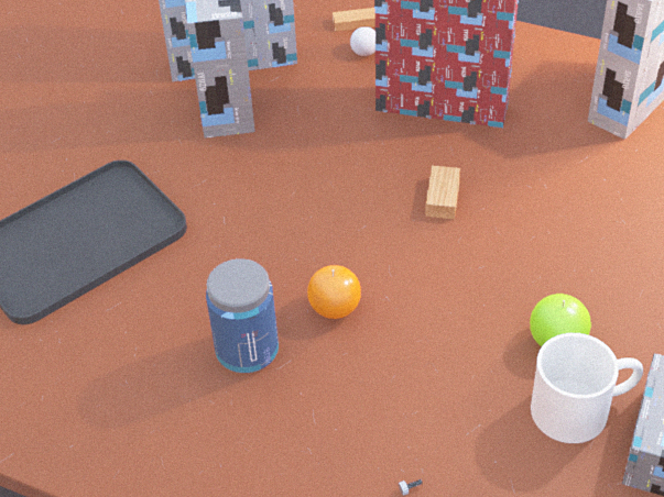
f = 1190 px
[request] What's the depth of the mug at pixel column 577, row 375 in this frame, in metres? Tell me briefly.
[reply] It's 1.35m away.
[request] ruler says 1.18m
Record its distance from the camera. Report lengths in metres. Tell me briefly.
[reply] It's 1.18m away.
